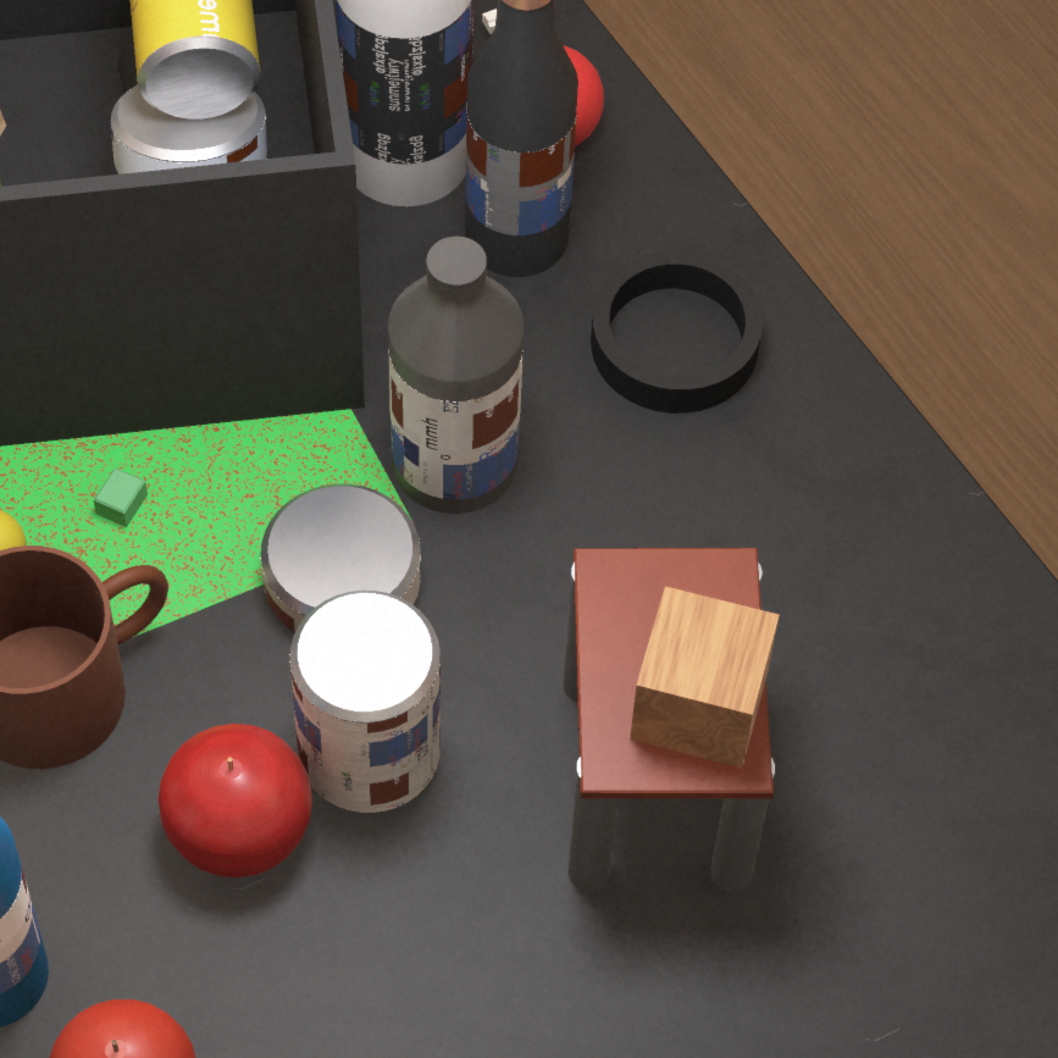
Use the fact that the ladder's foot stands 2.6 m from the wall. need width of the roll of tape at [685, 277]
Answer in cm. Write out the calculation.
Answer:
Distance ≈ 167.2 cm
Edge pixels: (593, 320), (759, 343)
Apparent size = √((759 − 593)² + (343 − 320)²) = 168 px
Focal length ≈ 3000 px
True size = distance × apparent size / focal length = 167.2 × 168 / 3000 = 9.4 cm
